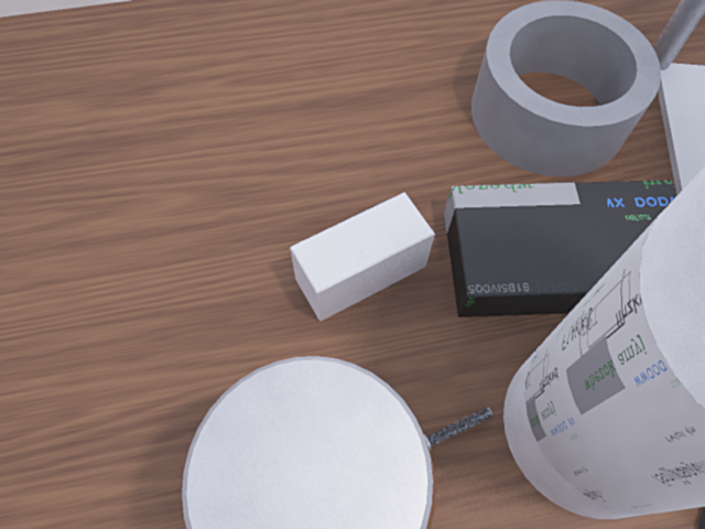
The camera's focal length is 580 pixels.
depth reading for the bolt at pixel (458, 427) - 11.3 inches.
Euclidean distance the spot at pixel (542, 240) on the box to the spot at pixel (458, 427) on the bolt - 4.3 inches.
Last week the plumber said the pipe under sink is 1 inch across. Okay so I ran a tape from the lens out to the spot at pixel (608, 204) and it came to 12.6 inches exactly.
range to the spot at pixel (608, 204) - 12.6 inches.
